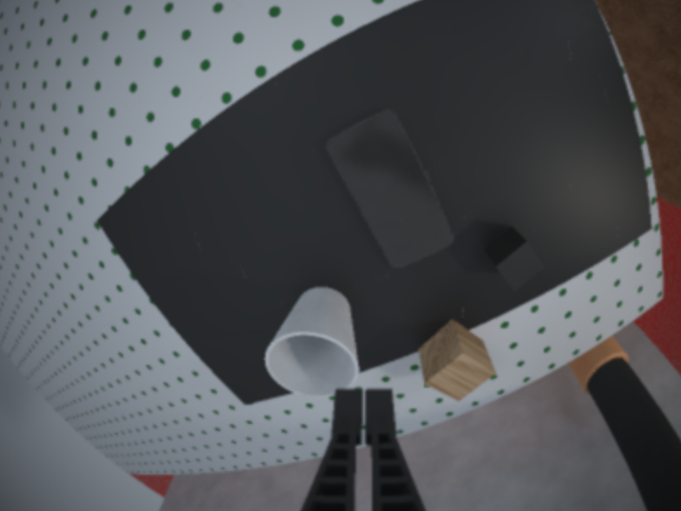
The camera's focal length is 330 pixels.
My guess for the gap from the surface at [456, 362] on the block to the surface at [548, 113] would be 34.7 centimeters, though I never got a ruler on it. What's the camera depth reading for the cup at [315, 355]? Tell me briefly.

The camera is separated from the cup at [315, 355] by 34.3 centimeters.

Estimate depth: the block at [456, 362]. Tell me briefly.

The distance between the lens and the block at [456, 362] is 31.4 centimeters.

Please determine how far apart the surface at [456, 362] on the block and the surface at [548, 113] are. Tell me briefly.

Straight-line distance, the surface at [456, 362] on the block to the surface at [548, 113]: 26.5 centimeters.

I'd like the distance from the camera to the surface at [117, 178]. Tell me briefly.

Along the camera's viewing axis, the surface at [117, 178] is 31.7 centimeters out.

